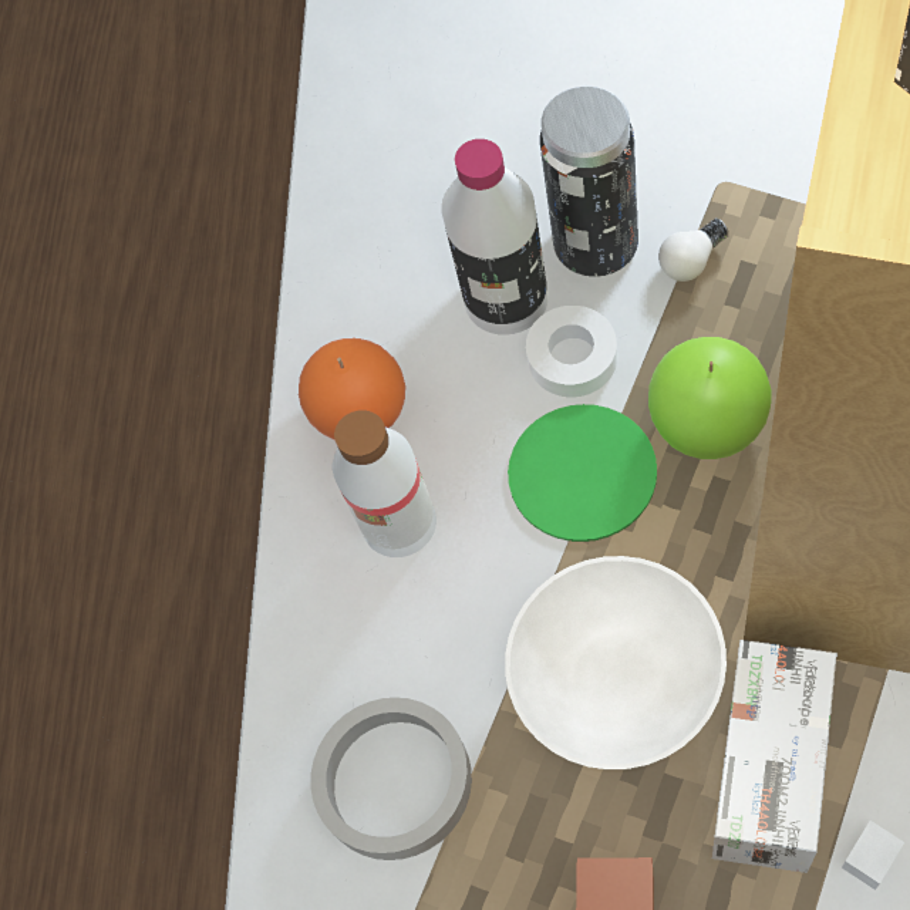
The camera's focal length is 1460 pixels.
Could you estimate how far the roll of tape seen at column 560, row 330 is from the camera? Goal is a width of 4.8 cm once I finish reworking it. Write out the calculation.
Real size ≈ 6.2 cm
Opposite edges: (526, 351), (616, 351)
Size in pixels = 616 − 526 = 90 px
Depth = focal length × real size ÷ size in pixels = 1460 × 6.2 ÷ 90 = 100.6 cm
